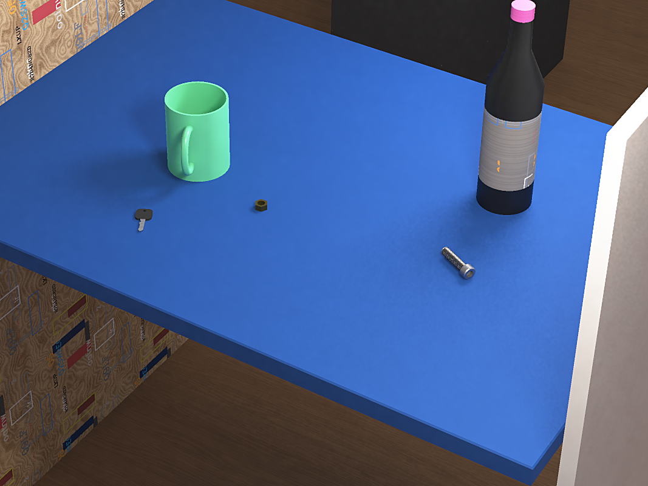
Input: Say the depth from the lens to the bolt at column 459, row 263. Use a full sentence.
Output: The scene depth at the bolt at column 459, row 263 is 2.15 metres.
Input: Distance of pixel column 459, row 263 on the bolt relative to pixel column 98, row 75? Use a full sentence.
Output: In the real scene, pixel column 459, row 263 on the bolt and pixel column 98, row 75 are separated by 0.7 metres, point to point.
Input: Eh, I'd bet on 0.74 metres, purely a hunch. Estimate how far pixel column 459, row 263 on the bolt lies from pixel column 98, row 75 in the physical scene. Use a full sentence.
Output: The vector from pixel column 459, row 263 on the bolt to pixel column 98, row 75 has a length of 0.7 metres.
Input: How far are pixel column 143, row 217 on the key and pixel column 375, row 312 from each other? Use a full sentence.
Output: The straight-line distance between pixel column 143, row 217 on the key and pixel column 375, row 312 is 0.36 metres.
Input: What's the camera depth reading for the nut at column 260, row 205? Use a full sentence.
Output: The distance between the lens and the nut at column 260, row 205 is 2.26 metres.
